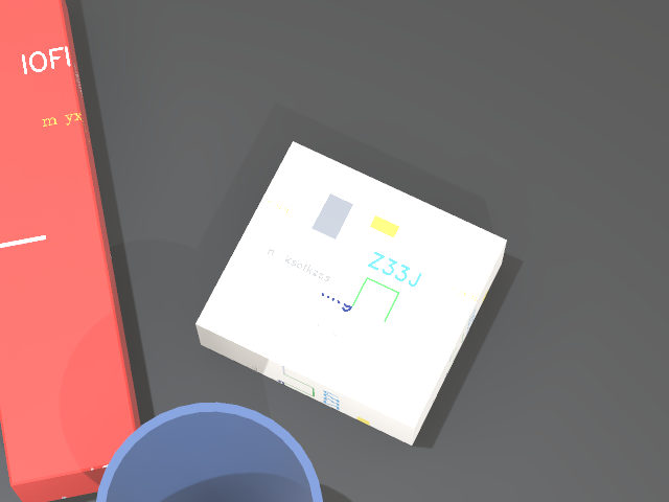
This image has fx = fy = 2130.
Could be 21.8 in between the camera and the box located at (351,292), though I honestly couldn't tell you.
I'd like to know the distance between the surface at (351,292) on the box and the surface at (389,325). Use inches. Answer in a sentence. The straight-line distance between the surface at (351,292) on the box and the surface at (389,325) is 0.7 in.
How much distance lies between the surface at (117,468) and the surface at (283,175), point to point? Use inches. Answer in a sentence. Taking depth into account, the surface at (117,468) and the surface at (283,175) are 5.8 in apart.
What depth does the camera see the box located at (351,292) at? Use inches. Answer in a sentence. The box located at (351,292) sits 29.5 in from the camera.
